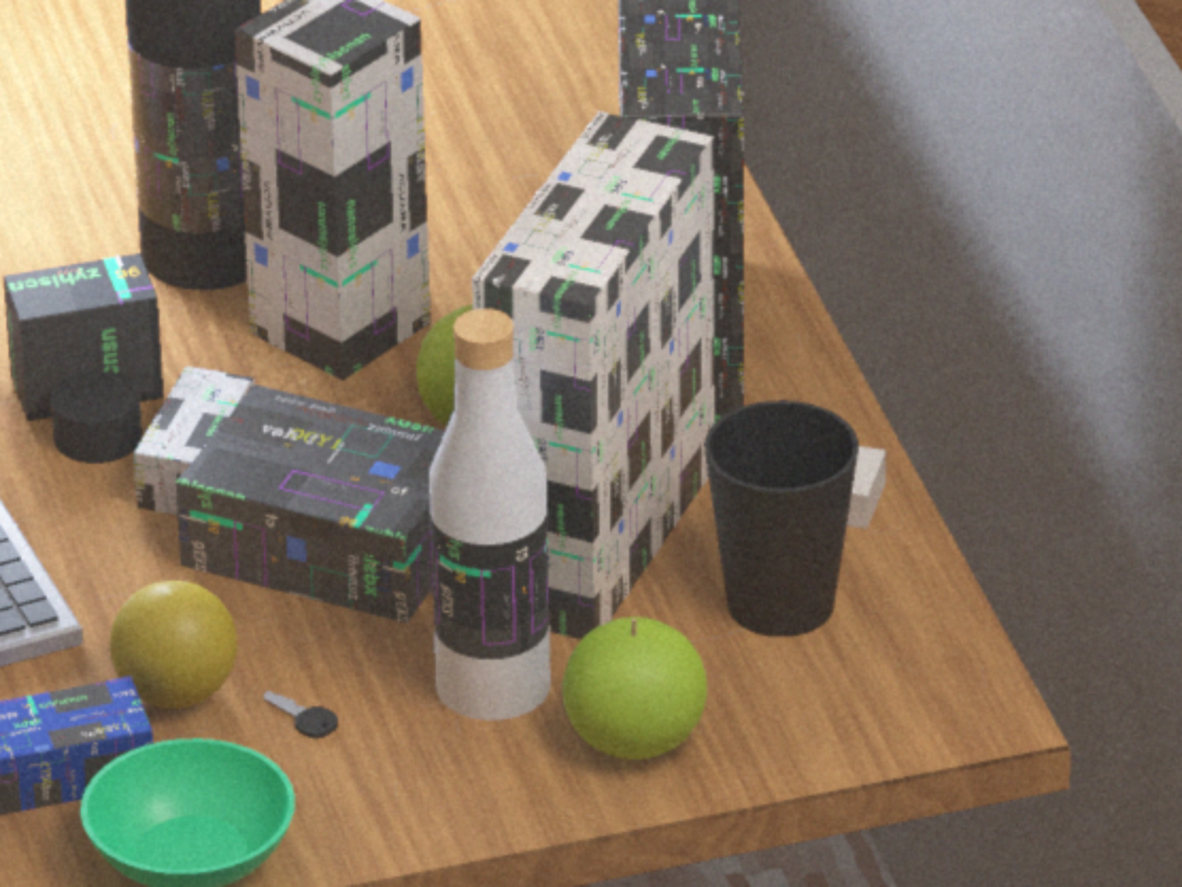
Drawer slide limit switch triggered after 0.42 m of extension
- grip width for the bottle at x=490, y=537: 0.06 m
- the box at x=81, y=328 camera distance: 3.89 m
